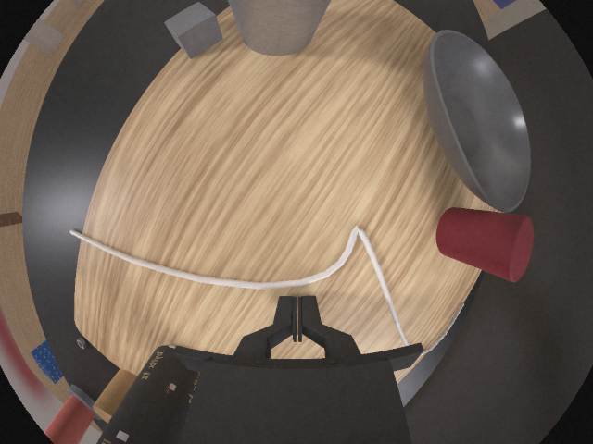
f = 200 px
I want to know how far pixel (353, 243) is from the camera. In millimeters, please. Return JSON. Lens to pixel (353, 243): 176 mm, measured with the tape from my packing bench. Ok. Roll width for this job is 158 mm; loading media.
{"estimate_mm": 176}
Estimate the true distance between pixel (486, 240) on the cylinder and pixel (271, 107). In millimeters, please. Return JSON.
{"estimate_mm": 221}
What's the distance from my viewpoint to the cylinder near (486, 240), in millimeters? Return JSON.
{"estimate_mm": 120}
